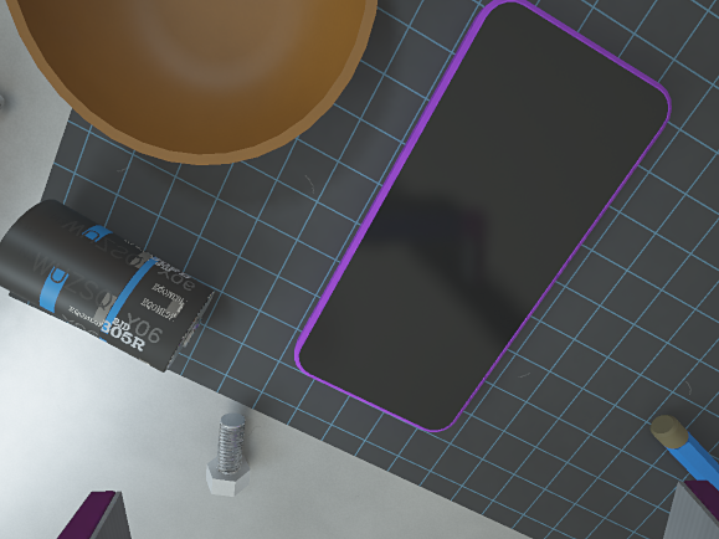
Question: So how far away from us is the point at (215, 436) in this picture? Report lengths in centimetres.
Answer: 20.5 centimeters.

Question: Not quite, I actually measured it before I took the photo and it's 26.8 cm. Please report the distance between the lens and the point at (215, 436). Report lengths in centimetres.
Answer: 26.8 centimeters.

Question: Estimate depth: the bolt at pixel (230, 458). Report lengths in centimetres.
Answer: 25.4 centimeters.

